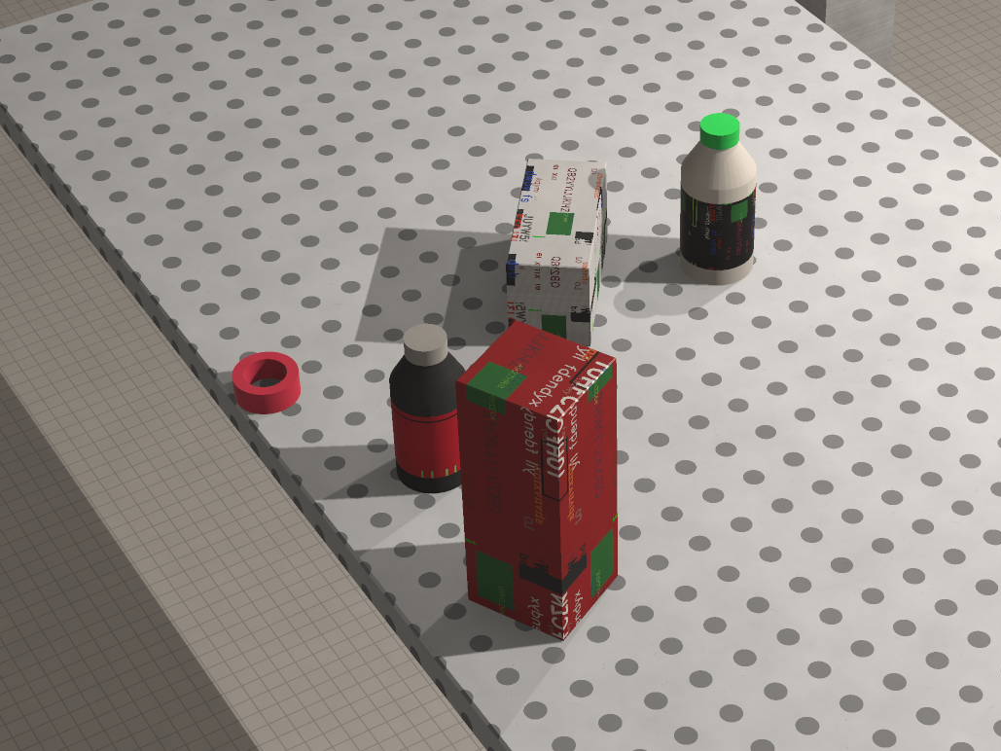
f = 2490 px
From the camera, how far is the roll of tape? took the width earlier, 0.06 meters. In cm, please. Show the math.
Actual size = 6.0 cm, as given
Opposite edges: (234, 386), (298, 379)
Size in pixels = √((298 − 234)² + (386 − 379)²) = 64 px
Depth = focal length × actual size ÷ size in pixels = 2490 × 6.0 ÷ 64 = 233.4 cm
